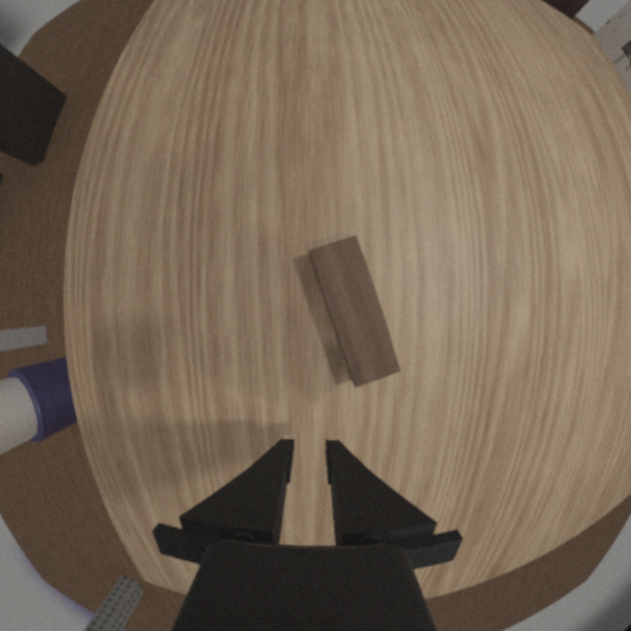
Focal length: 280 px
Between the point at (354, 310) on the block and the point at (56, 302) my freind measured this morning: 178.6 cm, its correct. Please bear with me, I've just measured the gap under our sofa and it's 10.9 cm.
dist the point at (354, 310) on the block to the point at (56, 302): 178.6 cm
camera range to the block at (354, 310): 17 cm
